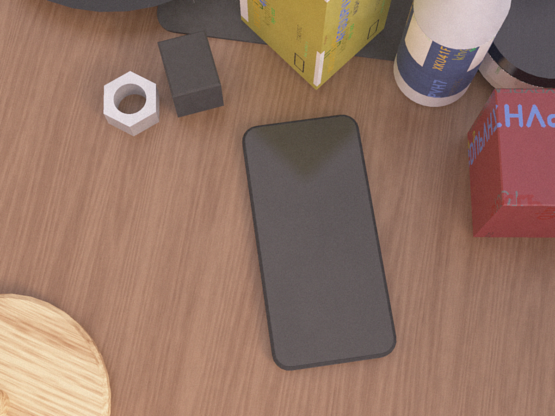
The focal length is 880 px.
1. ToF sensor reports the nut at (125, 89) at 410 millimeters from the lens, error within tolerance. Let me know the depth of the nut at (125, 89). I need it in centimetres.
41 centimetres.
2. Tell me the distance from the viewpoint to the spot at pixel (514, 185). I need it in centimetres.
~35 centimetres.
